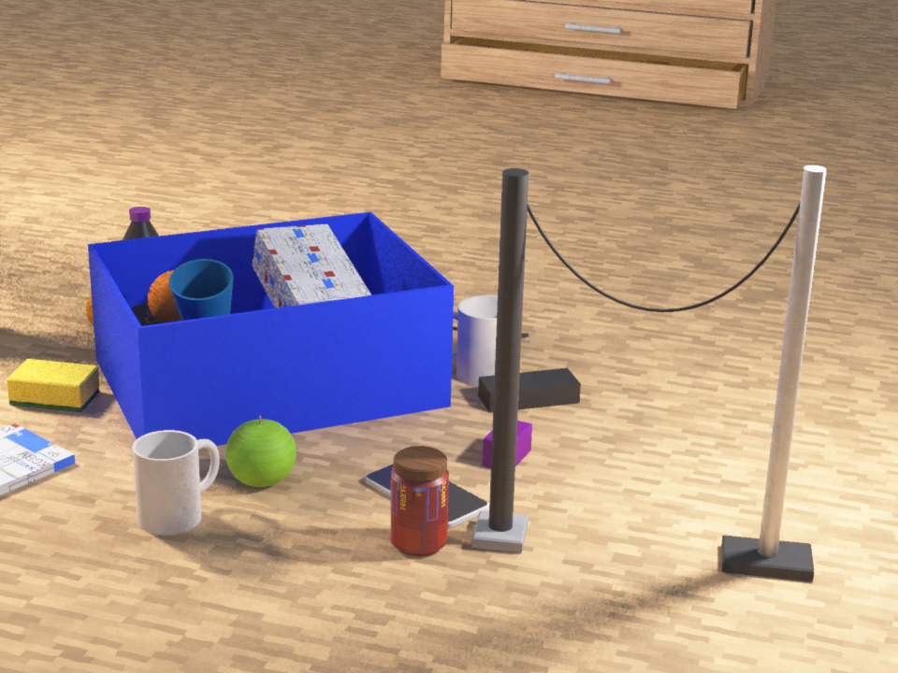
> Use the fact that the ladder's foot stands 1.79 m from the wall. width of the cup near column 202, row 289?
0.08 m
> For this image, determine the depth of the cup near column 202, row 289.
1.95 m
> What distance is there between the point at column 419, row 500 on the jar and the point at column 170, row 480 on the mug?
0.27 m
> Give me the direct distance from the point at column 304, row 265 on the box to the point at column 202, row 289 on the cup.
0.14 m
